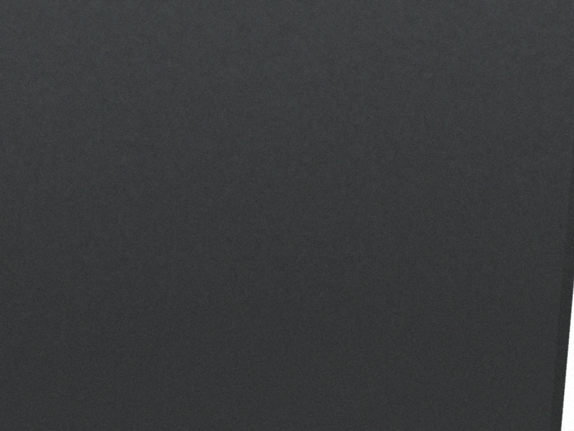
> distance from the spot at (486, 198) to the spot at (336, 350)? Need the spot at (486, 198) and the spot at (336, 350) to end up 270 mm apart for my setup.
46 mm
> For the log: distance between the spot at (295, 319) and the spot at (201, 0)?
72 mm
